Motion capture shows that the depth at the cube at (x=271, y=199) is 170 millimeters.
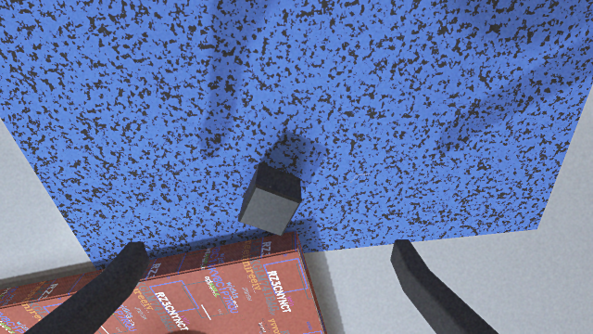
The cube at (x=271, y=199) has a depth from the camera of 170 millimeters.
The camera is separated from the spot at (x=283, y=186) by 178 millimeters.
